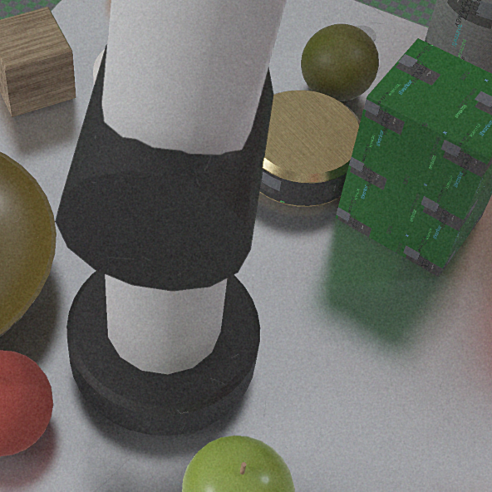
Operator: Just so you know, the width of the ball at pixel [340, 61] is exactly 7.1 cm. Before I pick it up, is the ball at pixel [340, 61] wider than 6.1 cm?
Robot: yes
